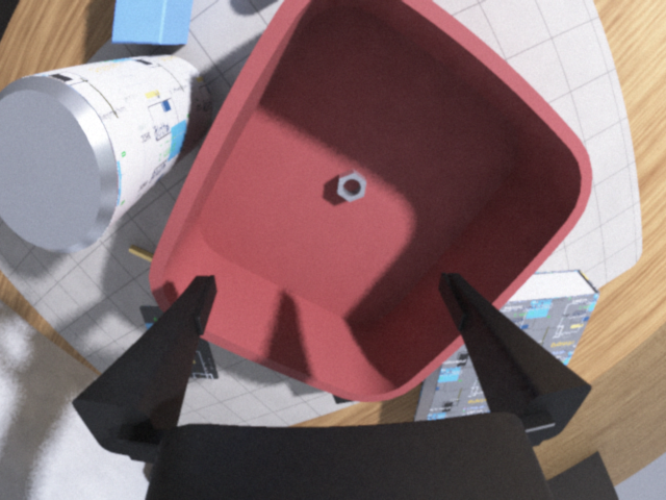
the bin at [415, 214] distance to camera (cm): 23.8
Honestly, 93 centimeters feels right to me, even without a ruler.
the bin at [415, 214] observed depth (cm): 23.8
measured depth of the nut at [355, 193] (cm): 22.4
